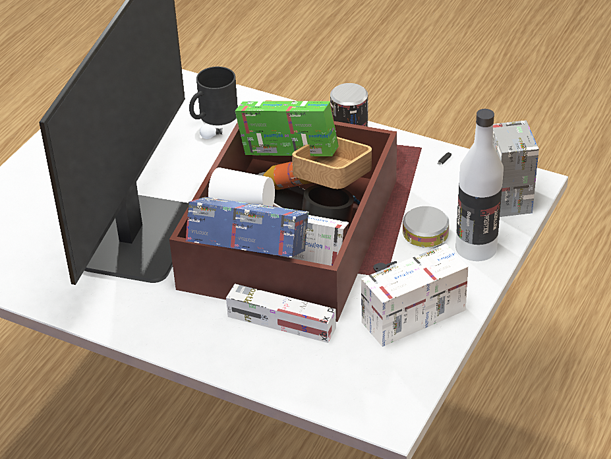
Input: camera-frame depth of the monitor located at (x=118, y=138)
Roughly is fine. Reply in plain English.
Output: 236cm from the camera.
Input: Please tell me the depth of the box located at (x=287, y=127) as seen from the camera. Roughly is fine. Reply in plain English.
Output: 254cm or so.
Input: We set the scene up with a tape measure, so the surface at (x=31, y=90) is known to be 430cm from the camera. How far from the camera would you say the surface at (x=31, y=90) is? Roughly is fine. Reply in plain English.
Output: That's 430cm.
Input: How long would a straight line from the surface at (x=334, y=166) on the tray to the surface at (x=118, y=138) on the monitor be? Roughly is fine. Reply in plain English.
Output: Straight line: 45cm.
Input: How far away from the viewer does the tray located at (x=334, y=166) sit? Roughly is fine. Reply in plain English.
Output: The depth is 272cm.
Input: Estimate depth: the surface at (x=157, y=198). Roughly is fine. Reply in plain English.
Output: The depth is 281cm.
